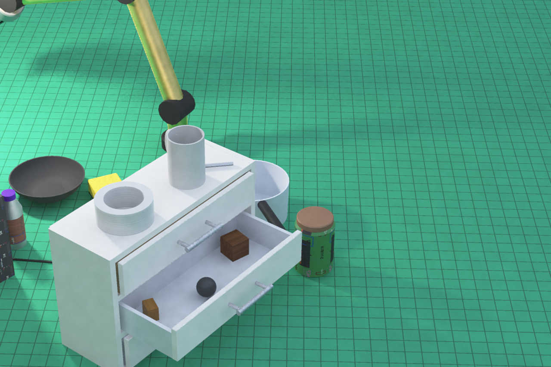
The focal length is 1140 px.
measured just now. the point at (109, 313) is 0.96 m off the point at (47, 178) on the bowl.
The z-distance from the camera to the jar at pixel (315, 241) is 3.17 m.
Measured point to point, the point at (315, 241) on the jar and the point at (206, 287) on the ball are 0.4 m apart.
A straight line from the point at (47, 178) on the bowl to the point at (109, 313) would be 0.96 m long.
